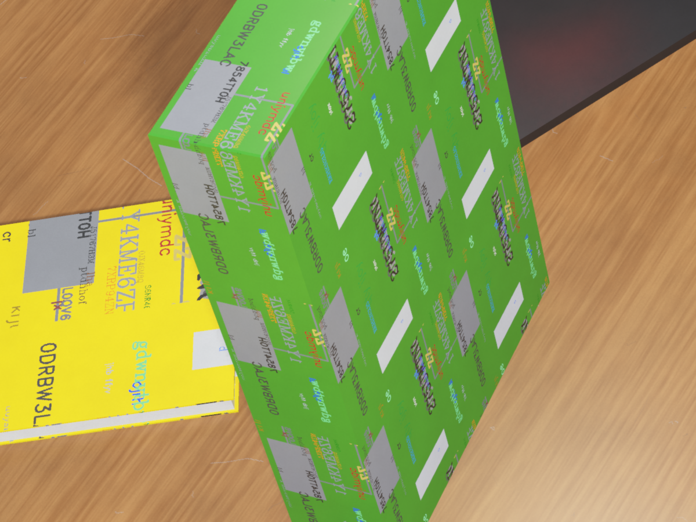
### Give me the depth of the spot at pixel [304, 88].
96.7 centimeters

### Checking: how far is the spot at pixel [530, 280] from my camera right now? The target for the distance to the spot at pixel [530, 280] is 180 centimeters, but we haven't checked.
123.7 centimeters

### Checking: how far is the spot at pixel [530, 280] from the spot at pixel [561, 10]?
22.1 centimeters

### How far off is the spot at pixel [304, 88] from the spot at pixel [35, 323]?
38.2 centimeters

